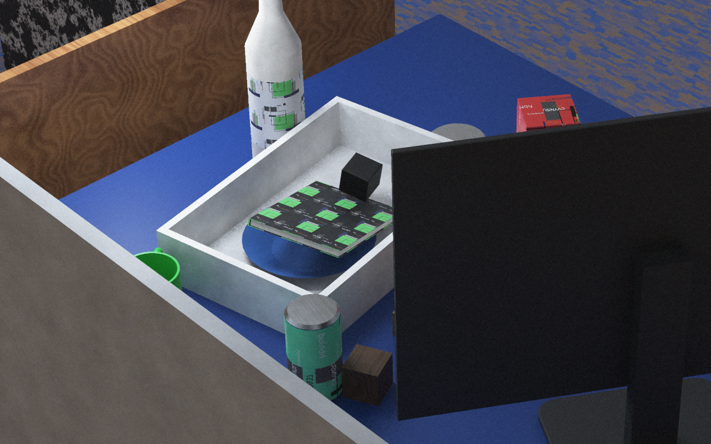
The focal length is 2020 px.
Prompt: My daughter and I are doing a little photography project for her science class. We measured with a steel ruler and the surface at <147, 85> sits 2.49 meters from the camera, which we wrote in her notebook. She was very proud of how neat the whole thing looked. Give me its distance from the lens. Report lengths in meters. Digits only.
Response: 2.49

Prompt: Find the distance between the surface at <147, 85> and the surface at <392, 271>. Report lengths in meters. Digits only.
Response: 0.49

